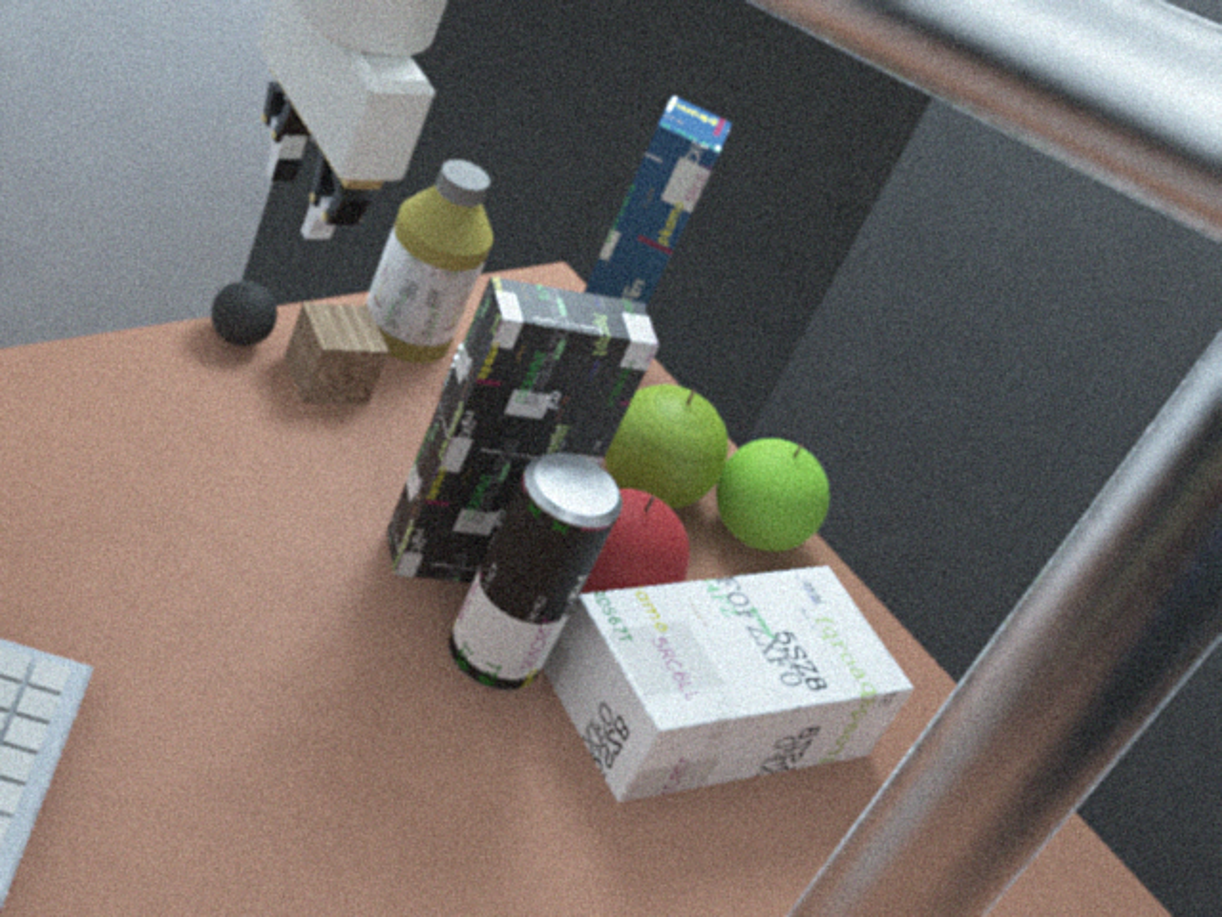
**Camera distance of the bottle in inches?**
46.8 inches

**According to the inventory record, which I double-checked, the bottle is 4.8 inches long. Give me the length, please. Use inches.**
4.8 inches

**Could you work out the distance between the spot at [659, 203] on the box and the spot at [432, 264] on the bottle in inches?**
5.5 inches

